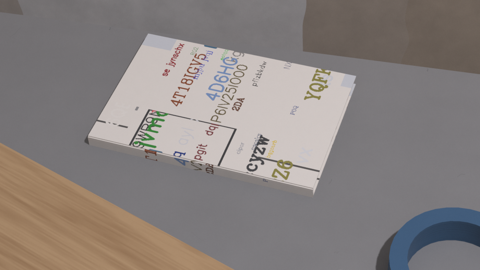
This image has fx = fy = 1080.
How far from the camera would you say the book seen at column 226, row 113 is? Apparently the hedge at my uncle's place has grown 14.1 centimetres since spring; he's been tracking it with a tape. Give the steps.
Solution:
Real span ≈ 20.0 cm
Endpoints: (117, 85), (335, 137)
Apparent span = √((335 − 117)² + (137 − 85)²) = 224 px
Distance from the camera = focal length × real span / apparent span = 1080 × 20.0 / 224 = 96.4 cm
